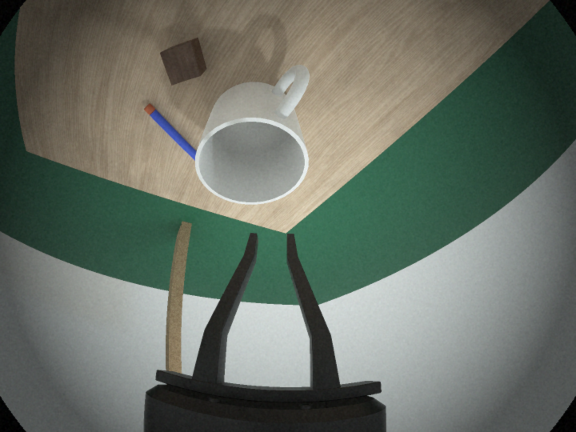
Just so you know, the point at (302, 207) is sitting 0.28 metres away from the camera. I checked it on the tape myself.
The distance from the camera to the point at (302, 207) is 0.28 metres.
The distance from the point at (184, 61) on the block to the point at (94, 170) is 0.186 metres.
